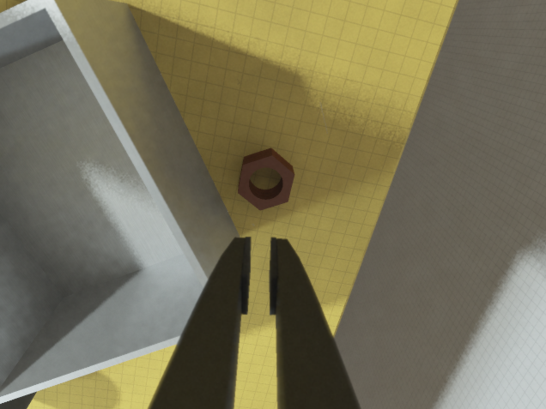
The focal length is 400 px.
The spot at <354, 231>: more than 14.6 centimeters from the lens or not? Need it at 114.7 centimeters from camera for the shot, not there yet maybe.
Yes

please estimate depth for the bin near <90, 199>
20.9 centimeters

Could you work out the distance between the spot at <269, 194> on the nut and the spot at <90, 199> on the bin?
9.3 centimeters

